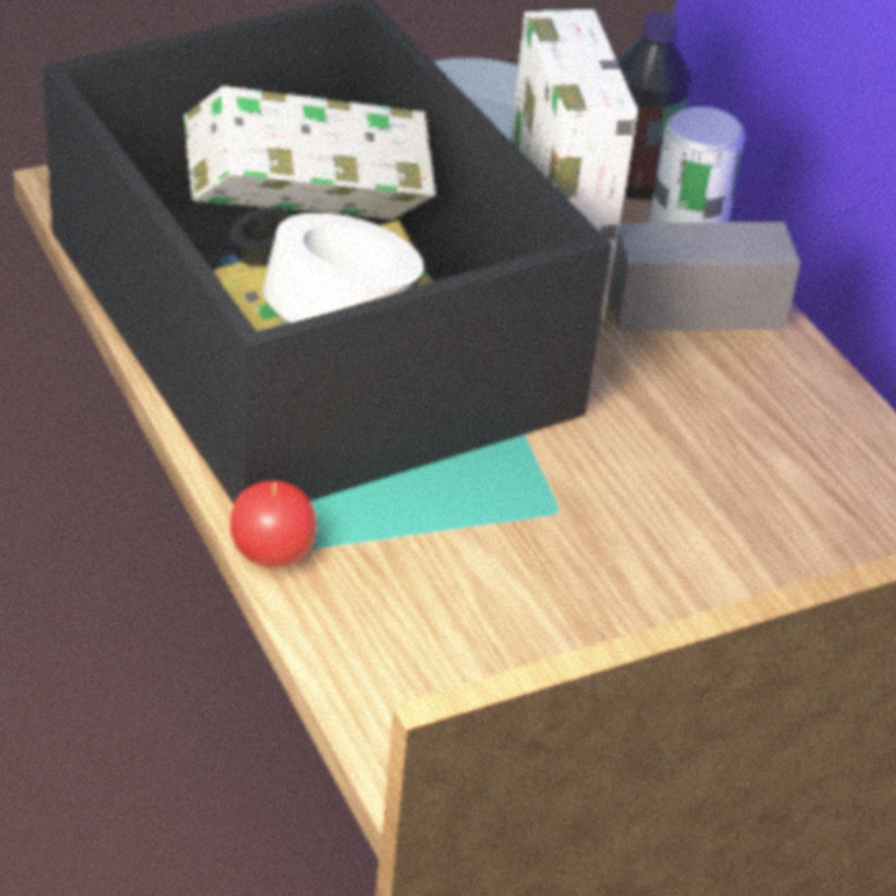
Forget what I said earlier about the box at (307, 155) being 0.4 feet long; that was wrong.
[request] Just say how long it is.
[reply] 0.7 feet
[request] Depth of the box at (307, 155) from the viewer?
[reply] 5.7 feet
